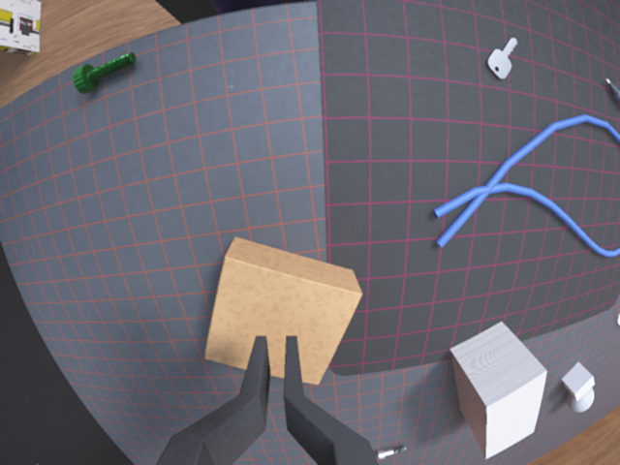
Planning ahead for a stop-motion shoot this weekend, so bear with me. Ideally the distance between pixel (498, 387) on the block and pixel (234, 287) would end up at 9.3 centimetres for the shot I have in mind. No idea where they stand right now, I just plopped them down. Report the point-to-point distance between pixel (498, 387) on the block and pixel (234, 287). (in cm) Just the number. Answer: 20.1
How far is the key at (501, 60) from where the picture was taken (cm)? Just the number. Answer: 15.7
